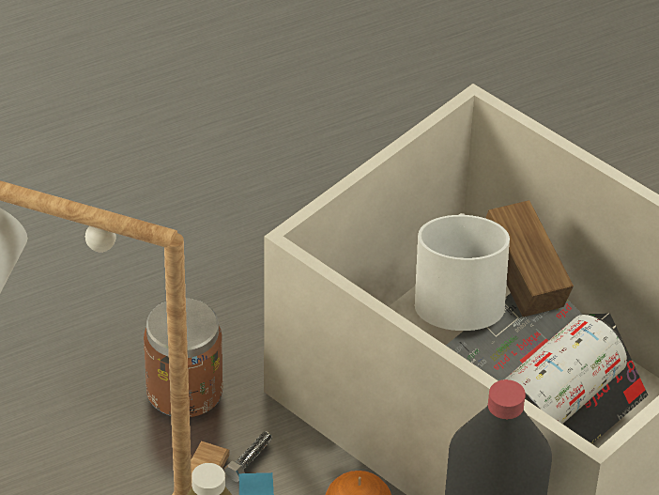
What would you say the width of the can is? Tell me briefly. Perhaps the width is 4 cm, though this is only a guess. It measures about 6 cm.
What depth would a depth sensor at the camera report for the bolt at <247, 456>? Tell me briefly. The camera is 234 cm from the bolt at <247, 456>.
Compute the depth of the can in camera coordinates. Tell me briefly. I'd estimate 220 cm.
